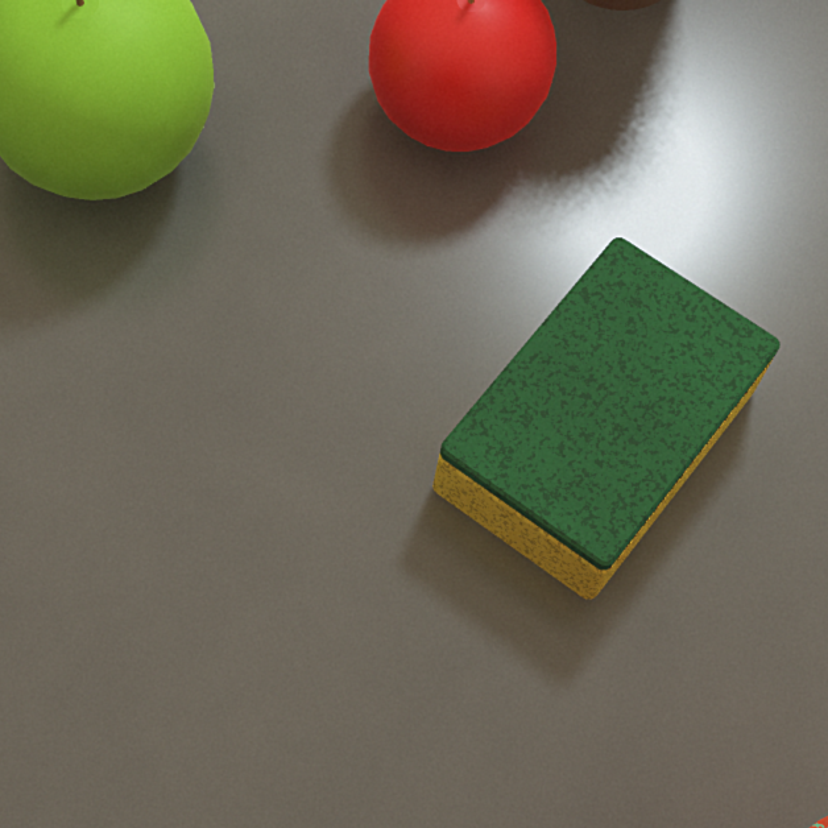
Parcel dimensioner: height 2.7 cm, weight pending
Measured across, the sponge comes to 6.6 cm.
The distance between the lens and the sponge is 55.1 cm.
